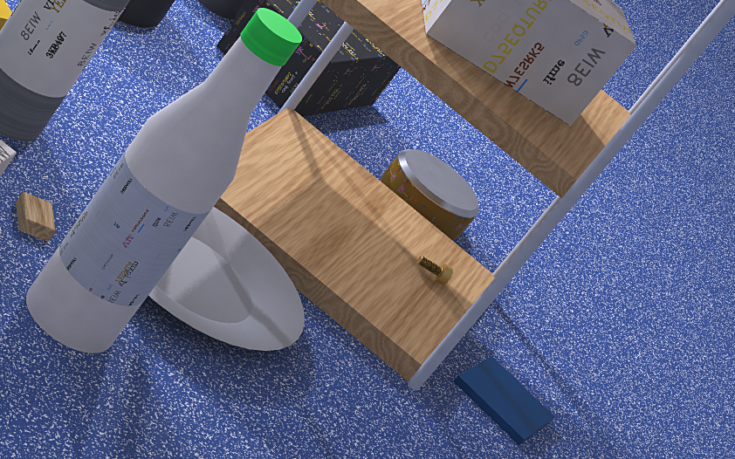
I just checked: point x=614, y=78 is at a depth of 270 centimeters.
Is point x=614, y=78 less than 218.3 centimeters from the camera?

no

